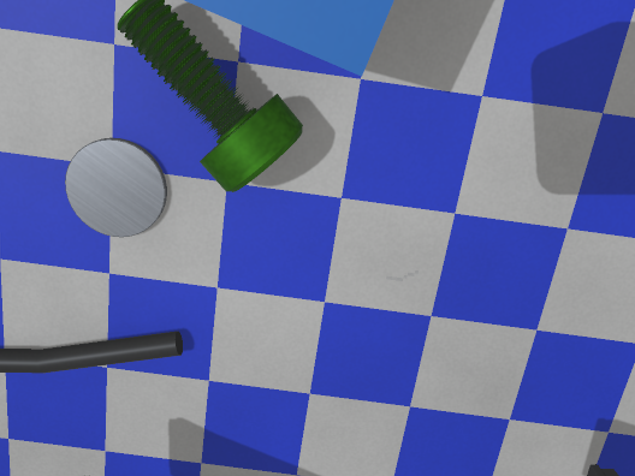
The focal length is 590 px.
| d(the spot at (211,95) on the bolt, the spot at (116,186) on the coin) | 3.1 cm |
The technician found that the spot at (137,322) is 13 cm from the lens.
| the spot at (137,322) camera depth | 13 cm |
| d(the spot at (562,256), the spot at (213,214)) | 7.4 cm |
